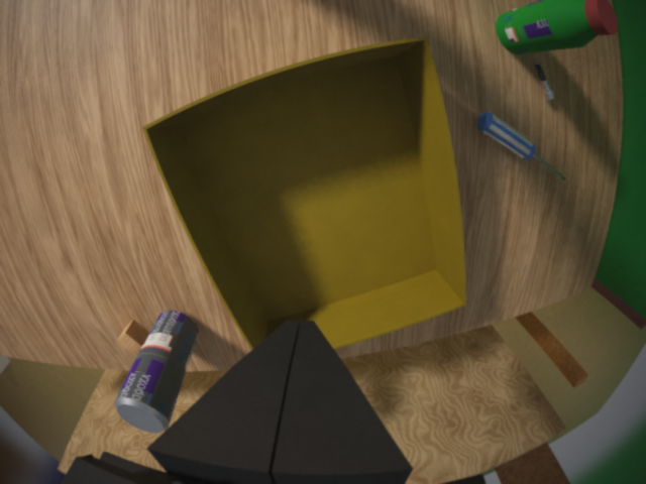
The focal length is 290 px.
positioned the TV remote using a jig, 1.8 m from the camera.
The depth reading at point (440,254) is 0.27 m.
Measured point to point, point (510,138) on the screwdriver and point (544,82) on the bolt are 0.09 m apart.
